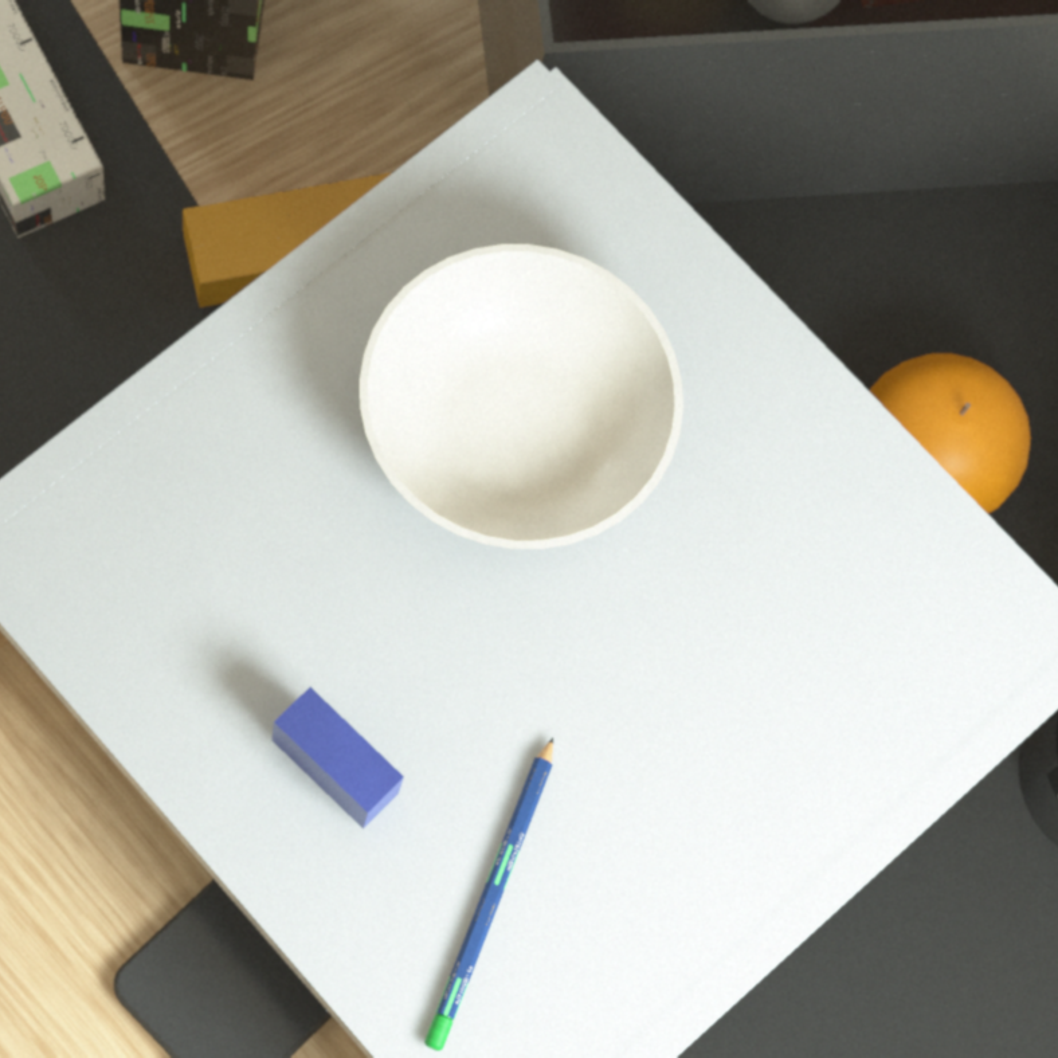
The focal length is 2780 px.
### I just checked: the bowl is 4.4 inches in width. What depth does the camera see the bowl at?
39 inches.

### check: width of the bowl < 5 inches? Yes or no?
Yes.

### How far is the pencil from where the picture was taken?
36.7 inches.

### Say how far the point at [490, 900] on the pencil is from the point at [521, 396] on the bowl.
7.2 inches.

